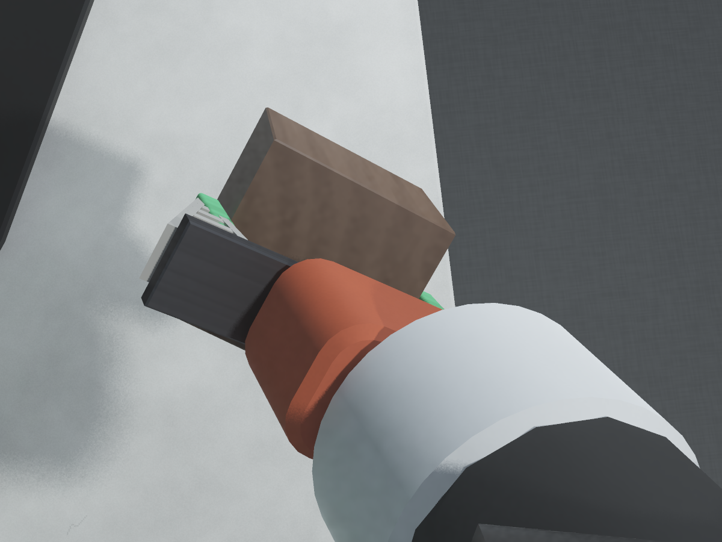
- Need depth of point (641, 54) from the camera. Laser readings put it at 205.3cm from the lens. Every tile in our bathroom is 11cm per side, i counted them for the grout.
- 205.3cm.
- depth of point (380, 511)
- ~30.4cm.
